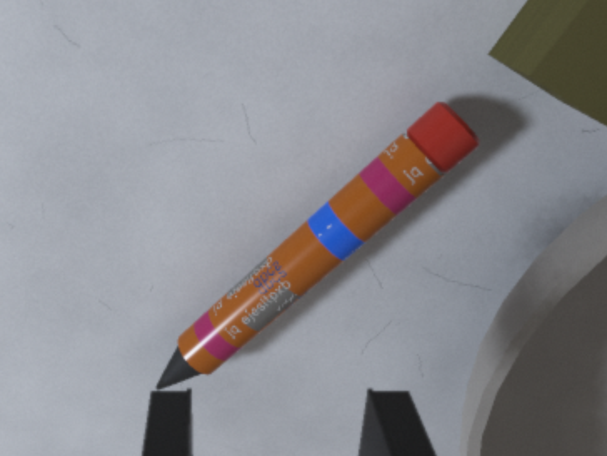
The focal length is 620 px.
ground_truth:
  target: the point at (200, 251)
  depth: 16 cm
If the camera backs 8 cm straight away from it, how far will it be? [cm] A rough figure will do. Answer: 24
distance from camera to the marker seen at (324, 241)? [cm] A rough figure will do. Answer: 15
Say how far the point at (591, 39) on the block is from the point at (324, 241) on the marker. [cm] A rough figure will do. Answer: 7
